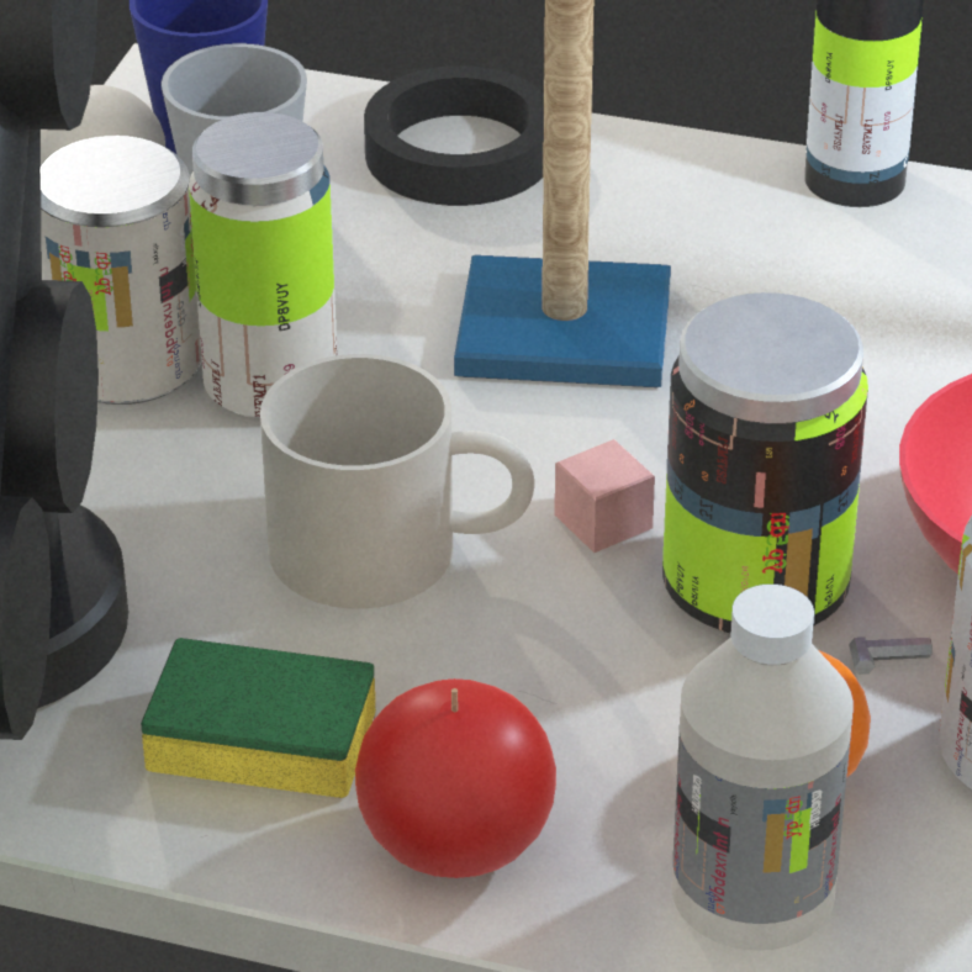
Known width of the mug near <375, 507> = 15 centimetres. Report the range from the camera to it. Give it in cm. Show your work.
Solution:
Real size ≈ 15.0 cm (from the question)
Endpoints: (264, 487), (531, 470)
Size in the image = √((531 - 264)² + (487 - 470)²) = 268 px
Focal length ≈ 3120 px
Distance from the camera = focal length × real size / size in the image = 3120 × 15.0 / 268 = 174.6 cm
